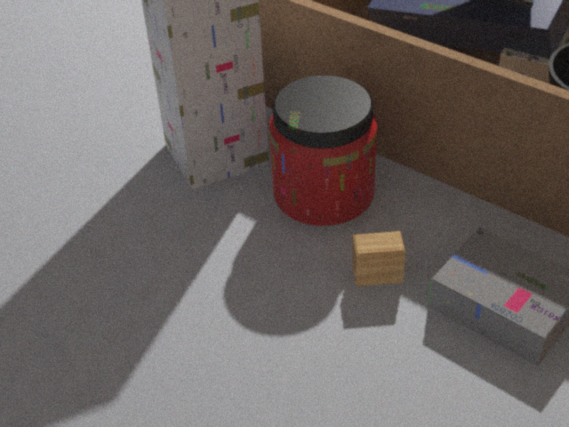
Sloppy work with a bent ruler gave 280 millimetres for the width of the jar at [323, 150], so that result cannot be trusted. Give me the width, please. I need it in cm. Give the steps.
Depth ≈ 66.9 cm
Edge pixels: (271, 150), (375, 150)
Span in the image = 375 - 271 = 104 px
Focal length ≈ 890 px
True span = depth × span in the image / focal length = 66.9 × 104 / 890 = 7.8 cm
